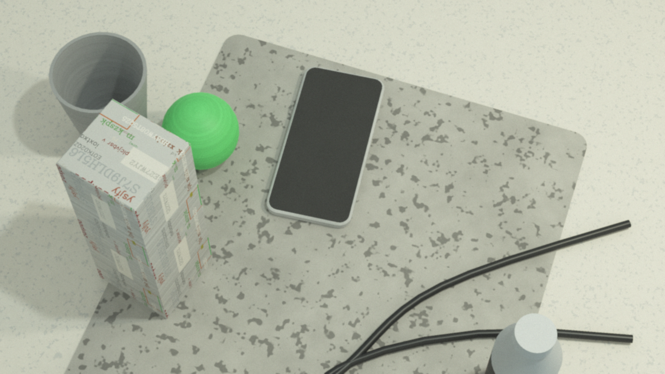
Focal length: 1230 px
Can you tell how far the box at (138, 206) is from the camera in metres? 0.849
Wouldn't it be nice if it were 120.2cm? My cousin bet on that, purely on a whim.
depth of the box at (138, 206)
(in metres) 0.849
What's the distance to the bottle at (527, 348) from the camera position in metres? 0.864
